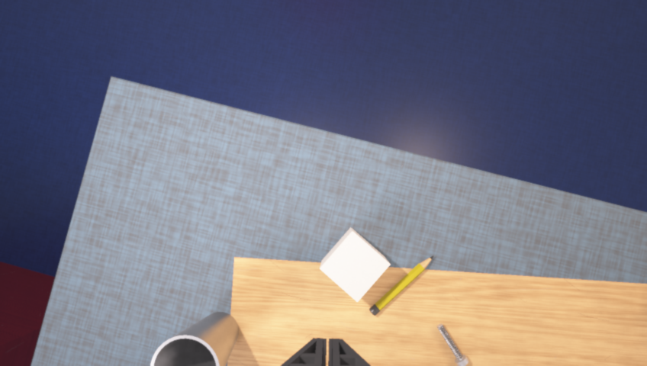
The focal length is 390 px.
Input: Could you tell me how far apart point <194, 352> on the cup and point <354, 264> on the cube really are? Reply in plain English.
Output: The segment joining point <194, 352> on the cup and point <354, 264> on the cube has a length of 21.7 centimeters.
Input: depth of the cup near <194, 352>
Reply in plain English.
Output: The range from the camera to the cup near <194, 352> is 45.6 centimeters.
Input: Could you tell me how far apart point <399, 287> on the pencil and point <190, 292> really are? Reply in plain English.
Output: The direct distance between point <399, 287> on the pencil and point <190, 292> works out to 26.4 centimeters.
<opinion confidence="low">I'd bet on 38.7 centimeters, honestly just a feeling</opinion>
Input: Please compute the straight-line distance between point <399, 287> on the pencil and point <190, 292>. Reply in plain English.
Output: Measured point to point, point <399, 287> on the pencil and point <190, 292> are 26.4 centimeters apart.
